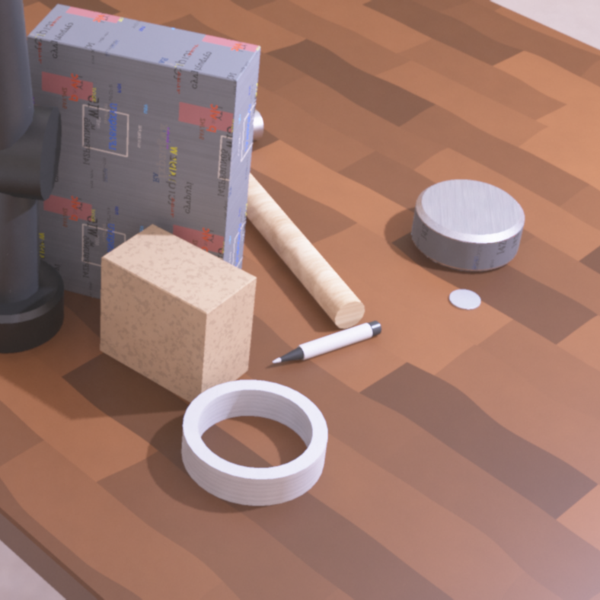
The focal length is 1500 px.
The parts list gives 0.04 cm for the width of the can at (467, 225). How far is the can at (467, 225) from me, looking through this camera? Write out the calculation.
0.04 cm can't be right, so I'll go by the picture.
Real size: about 8.3 cm
Edges: (413, 216), (521, 234)
Apparent size = sqrt((521 - 413)^2 + (234 - 216)^2) = 109 px
Distance = focal length * real size / apparent size = 1500 * 8.3 / 109 = 114.2 cm
